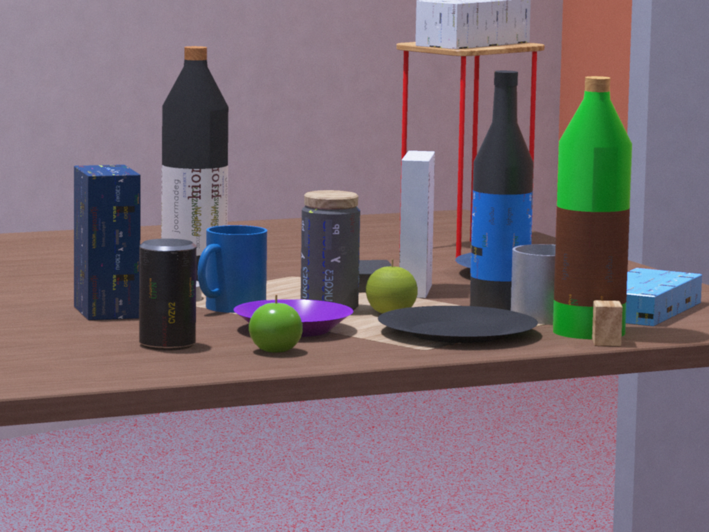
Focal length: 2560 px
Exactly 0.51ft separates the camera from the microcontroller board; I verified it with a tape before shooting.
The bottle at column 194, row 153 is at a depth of 11ft.
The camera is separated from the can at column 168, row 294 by 9.7ft.
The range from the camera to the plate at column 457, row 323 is 10.3ft.
